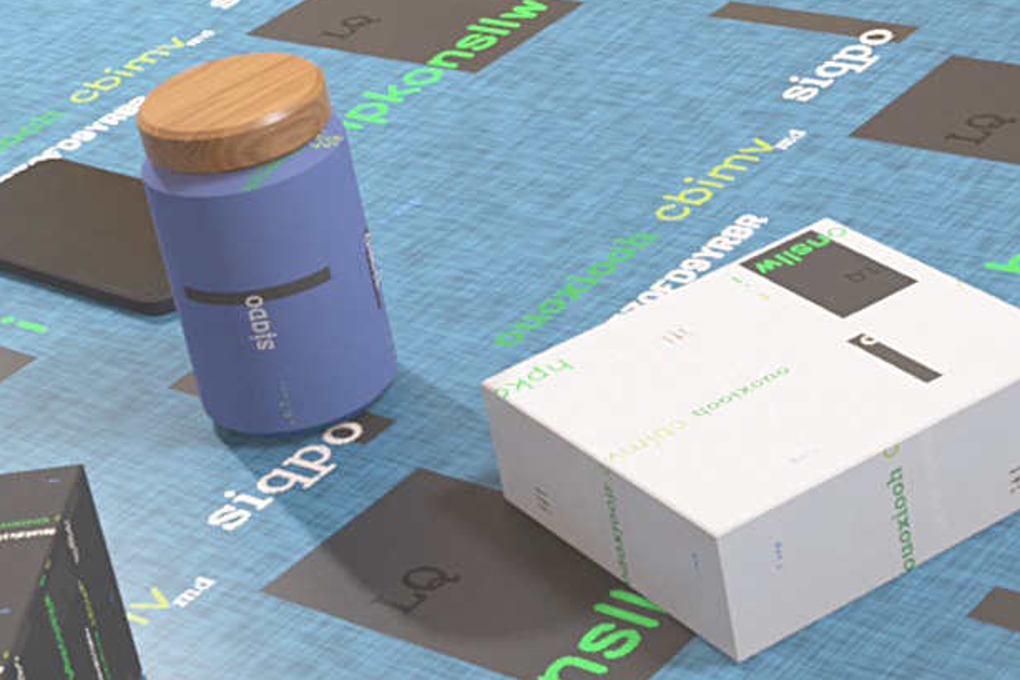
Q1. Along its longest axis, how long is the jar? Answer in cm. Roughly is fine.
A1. 12

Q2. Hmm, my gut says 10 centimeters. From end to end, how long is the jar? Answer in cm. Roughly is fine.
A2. 12

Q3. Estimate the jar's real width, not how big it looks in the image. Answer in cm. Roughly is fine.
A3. 6

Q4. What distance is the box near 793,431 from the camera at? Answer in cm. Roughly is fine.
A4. 78

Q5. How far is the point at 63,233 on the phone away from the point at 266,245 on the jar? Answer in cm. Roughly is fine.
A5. 21

